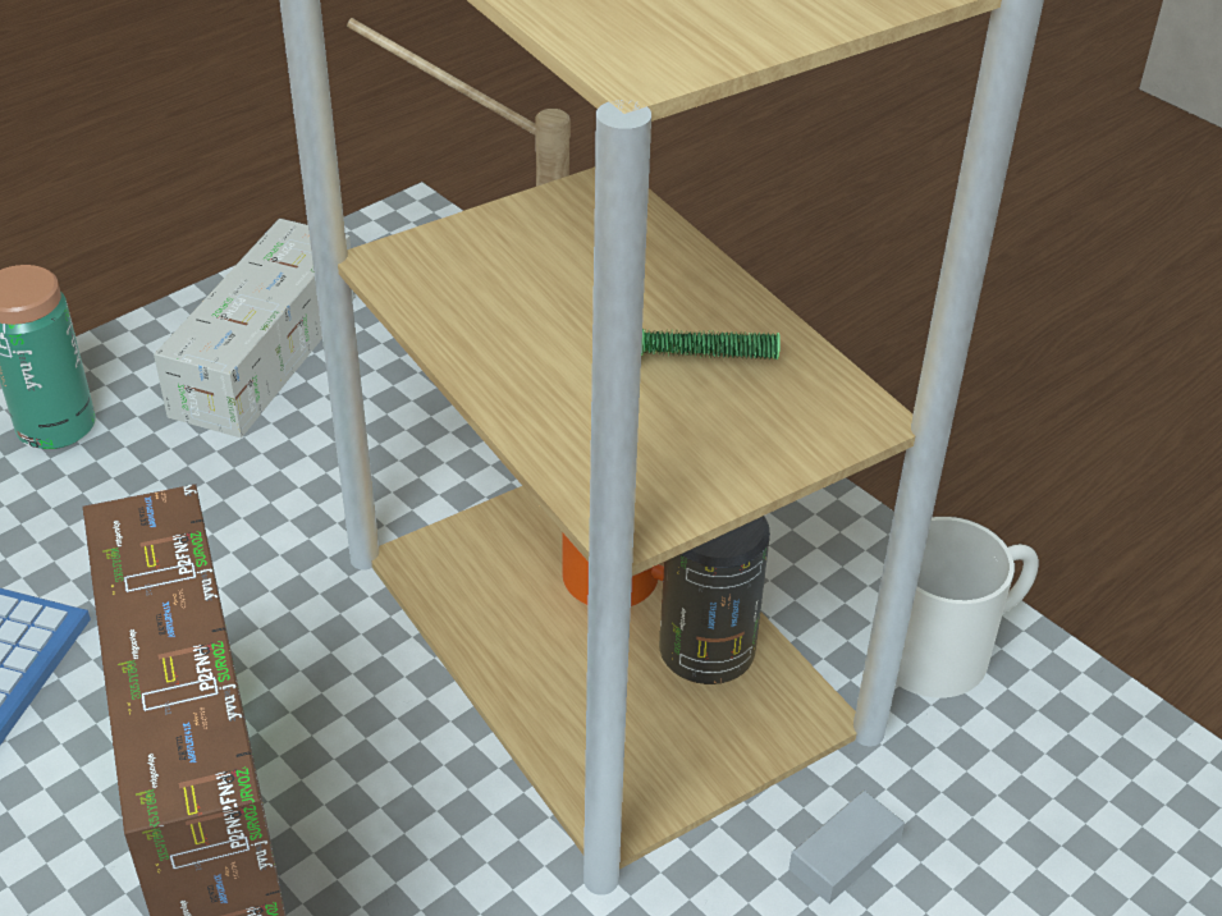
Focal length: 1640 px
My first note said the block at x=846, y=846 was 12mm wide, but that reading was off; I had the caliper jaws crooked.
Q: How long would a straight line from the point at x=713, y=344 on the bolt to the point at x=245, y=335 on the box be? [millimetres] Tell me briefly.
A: Approximately 487 millimeters.
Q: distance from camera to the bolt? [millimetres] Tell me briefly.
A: 925 millimeters, roughly.
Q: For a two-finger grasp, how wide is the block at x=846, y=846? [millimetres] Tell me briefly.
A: Approximately 37 millimeters.
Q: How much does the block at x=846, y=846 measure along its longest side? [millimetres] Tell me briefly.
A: About 71 millimeters.
